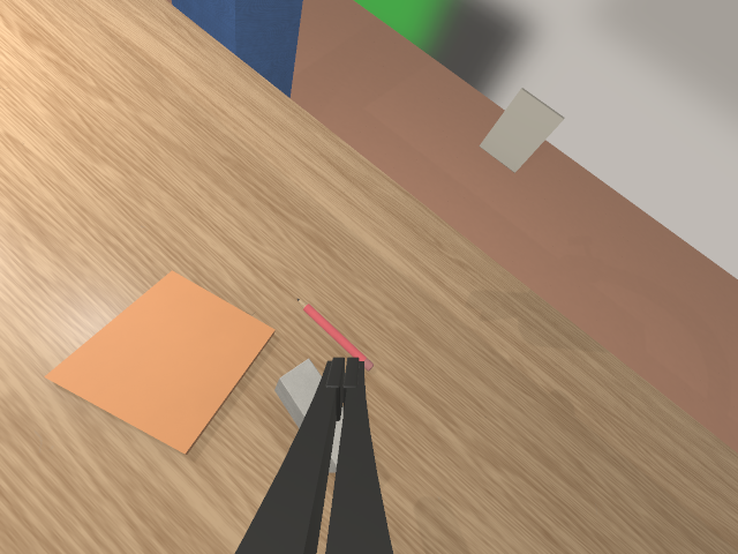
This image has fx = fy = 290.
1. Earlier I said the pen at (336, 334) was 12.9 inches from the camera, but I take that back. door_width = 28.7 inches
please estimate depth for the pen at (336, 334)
10.8 inches
